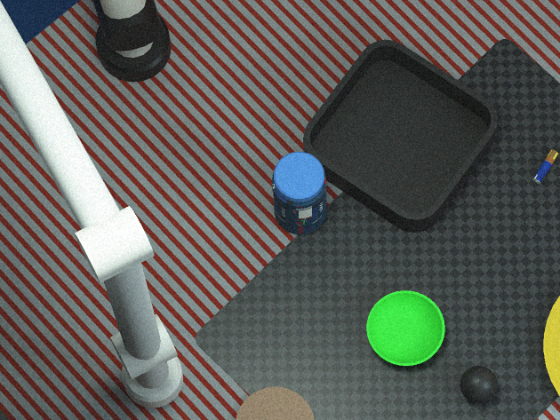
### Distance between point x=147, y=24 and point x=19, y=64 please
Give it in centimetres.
41 cm

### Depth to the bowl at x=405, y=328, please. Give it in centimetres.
254 cm

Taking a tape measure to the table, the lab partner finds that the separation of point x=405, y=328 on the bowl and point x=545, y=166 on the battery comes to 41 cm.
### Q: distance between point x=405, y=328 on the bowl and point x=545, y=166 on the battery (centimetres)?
41 cm

